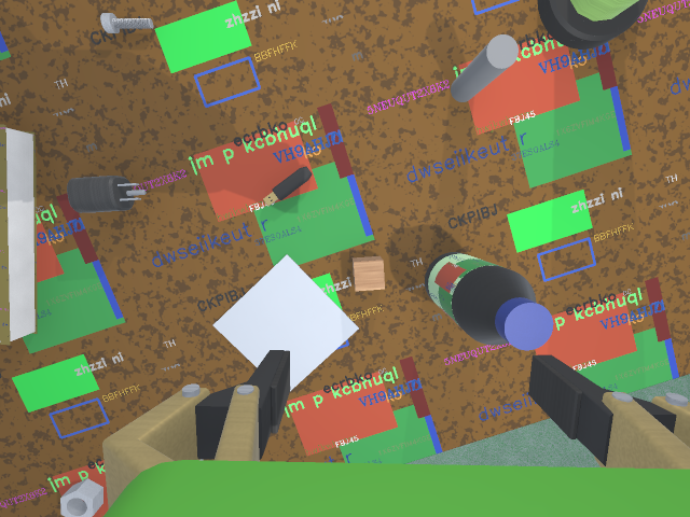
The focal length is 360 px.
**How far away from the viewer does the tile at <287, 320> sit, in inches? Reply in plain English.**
The tile at <287, 320> sits about 14.2 in away.

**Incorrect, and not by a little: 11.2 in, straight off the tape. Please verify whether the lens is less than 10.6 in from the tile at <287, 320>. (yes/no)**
no

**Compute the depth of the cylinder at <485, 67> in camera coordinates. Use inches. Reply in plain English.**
It's 8.2 in away.

